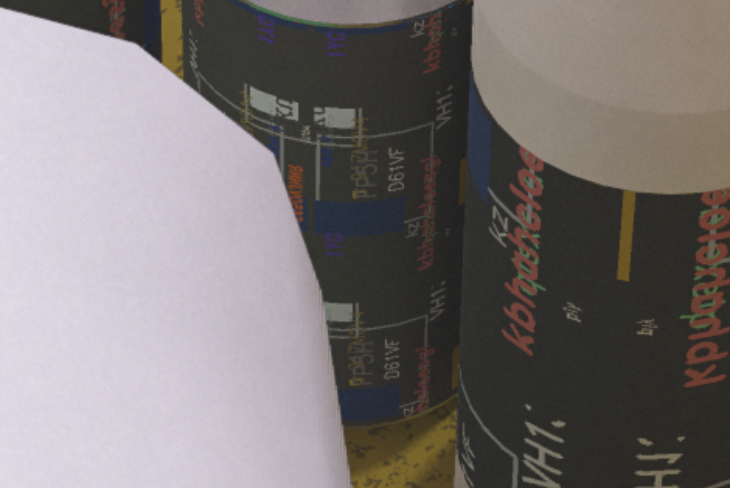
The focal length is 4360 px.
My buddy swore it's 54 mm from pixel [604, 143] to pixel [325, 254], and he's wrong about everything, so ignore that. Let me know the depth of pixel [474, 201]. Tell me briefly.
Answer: 821 mm, roughly.
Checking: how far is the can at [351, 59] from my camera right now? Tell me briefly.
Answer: About 824 mm.
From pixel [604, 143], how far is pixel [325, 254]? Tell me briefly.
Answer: Around 101 mm.
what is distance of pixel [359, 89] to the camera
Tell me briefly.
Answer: Maybe 830 mm.
